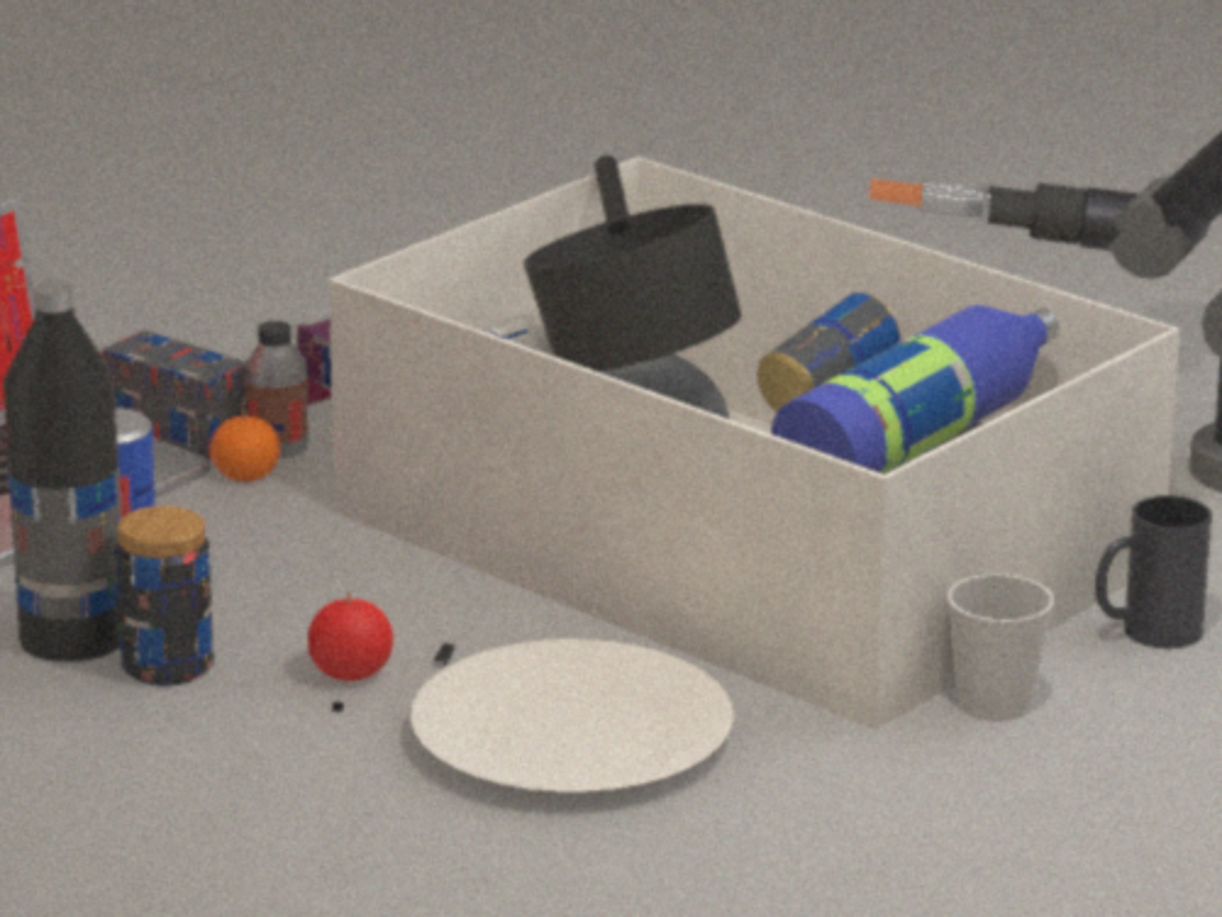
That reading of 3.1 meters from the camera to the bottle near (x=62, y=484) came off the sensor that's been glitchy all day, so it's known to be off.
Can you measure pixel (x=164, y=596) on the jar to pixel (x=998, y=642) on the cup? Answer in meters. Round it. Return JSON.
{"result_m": 0.7}
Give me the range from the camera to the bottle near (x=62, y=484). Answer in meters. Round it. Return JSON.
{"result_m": 3.4}
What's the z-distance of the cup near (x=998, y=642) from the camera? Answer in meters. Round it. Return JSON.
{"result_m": 3.3}
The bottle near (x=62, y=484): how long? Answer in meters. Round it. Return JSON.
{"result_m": 0.3}
